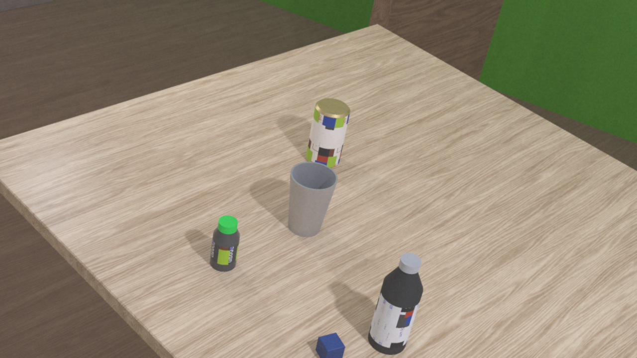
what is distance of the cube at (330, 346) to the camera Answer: 1203 mm
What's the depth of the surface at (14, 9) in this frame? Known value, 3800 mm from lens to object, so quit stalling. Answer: 3800 mm
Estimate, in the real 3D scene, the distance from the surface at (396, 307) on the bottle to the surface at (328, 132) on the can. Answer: 463 mm
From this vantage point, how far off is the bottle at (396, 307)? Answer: 1193 mm
